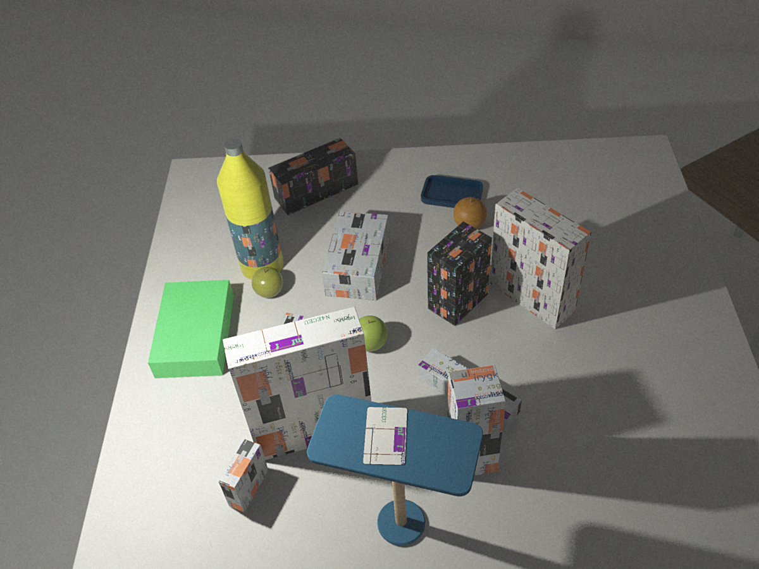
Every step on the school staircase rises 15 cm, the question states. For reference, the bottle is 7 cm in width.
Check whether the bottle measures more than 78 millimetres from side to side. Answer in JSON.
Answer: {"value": false}
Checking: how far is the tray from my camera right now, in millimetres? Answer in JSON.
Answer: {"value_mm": 1426}
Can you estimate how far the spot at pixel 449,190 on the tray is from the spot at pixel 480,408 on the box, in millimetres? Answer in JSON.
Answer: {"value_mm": 578}
